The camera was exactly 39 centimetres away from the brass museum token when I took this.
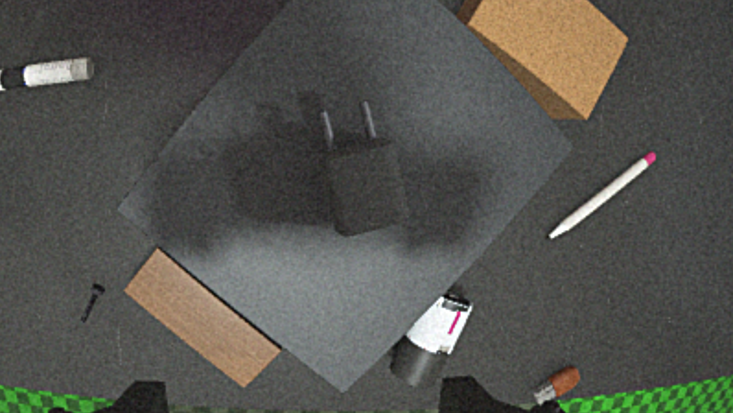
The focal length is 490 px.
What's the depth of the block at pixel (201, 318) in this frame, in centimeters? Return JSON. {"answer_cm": 28.5}
